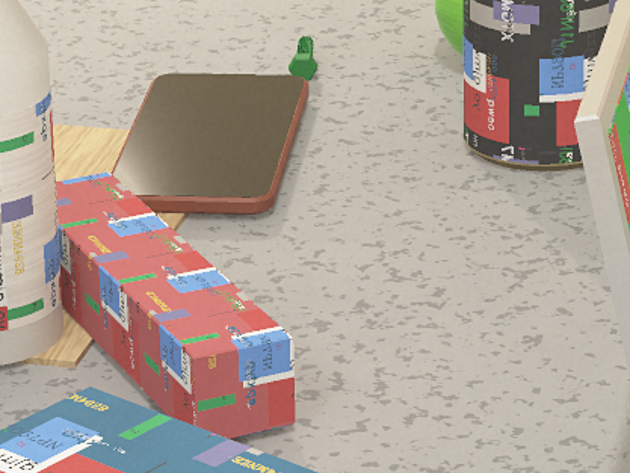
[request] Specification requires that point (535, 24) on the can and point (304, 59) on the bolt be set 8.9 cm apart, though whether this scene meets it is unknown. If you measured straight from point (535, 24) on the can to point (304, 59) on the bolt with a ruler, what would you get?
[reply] approx. 17.6 cm
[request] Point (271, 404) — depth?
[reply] approx. 126.6 cm
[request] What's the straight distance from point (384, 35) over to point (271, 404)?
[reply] approx. 46 cm
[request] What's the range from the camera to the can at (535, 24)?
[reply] approx. 148.4 cm
